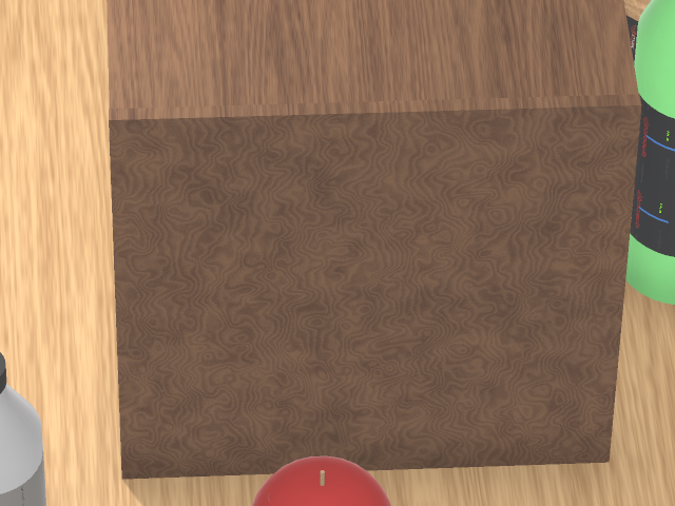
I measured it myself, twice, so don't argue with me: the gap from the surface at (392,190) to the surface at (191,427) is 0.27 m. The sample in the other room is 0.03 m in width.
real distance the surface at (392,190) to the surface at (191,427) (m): 0.27
